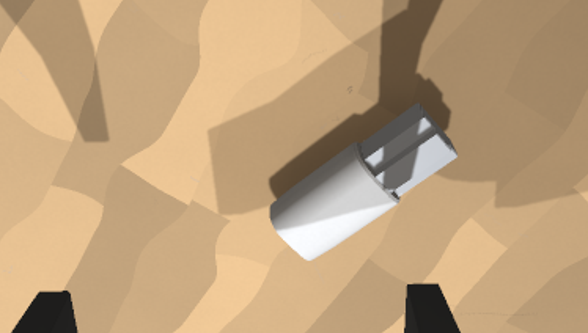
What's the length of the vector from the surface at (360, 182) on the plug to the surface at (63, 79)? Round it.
6 cm
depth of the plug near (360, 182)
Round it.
12 cm
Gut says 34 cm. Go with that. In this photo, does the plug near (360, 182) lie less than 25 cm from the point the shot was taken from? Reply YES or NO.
YES
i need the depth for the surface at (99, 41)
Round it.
12 cm
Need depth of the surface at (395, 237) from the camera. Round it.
15 cm
